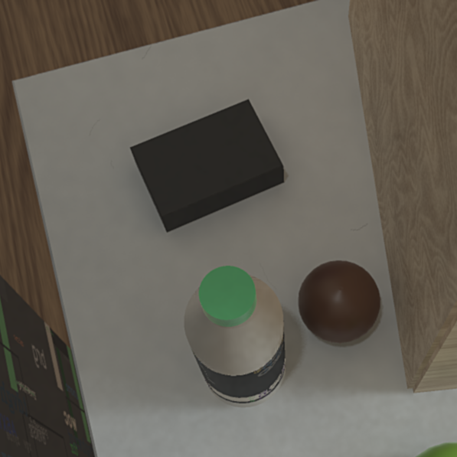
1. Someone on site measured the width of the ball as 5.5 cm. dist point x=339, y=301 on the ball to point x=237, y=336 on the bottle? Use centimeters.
approximately 11.3 cm
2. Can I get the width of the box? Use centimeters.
approximately 6.8 cm
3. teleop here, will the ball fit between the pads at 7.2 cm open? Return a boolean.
true
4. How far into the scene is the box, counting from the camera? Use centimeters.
approximately 63.4 cm
